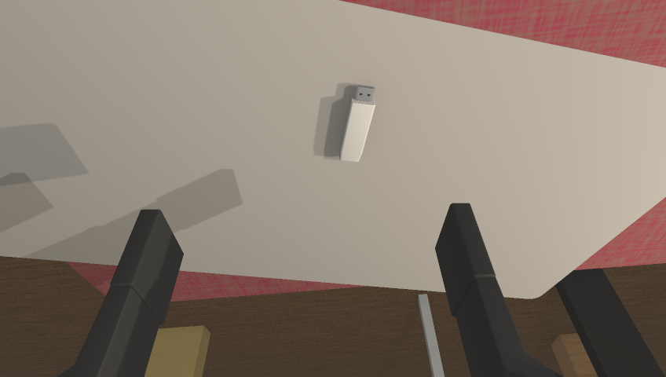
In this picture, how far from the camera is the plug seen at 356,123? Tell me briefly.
In camera coordinates, the plug seen at 356,123 has a depth of 182 mm.

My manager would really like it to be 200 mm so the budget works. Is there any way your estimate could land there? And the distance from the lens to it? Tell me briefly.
The range from the camera to the plug seen at 356,123 is 182 mm.

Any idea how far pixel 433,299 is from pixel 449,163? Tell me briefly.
From pixel 433,299 to pixel 449,163 it is 2183 mm.

